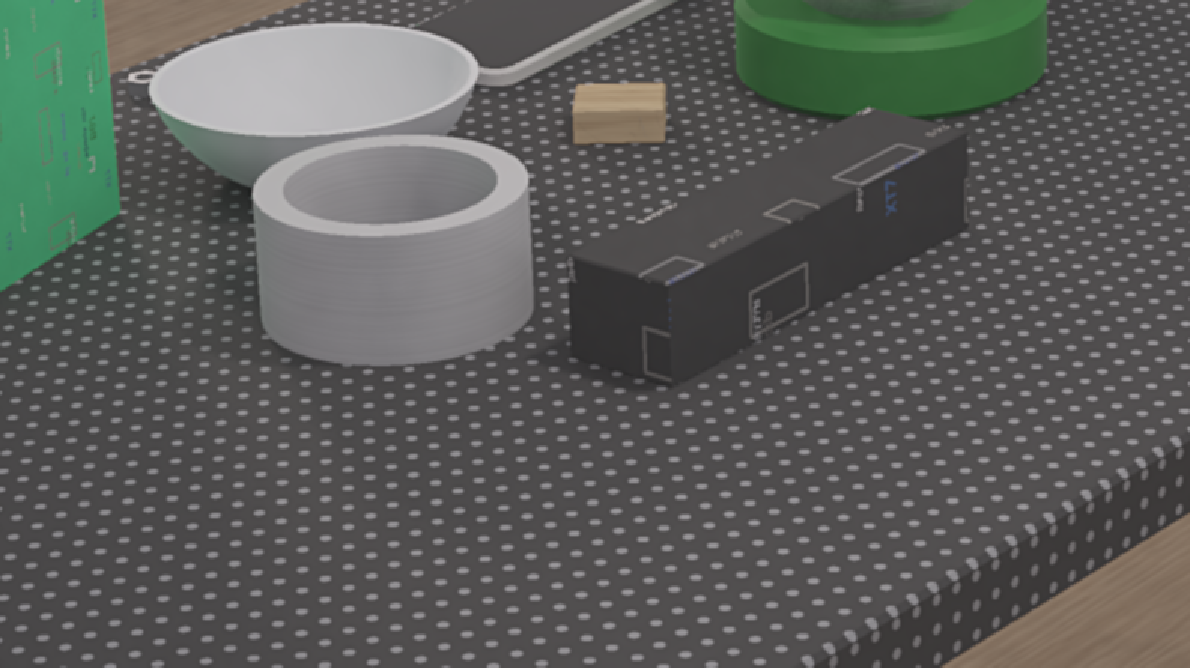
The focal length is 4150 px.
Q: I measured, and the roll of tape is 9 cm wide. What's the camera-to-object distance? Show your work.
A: True size = 9.0 cm (as stated)
Endpoints: (258, 258), (530, 241)
Size in pixels = √((530 - 258)² + (258 - 241)²) = 273 px
Depth = focal length × true size / size in pixels = 4150 × 9.0 / 273 = 136.8 cm
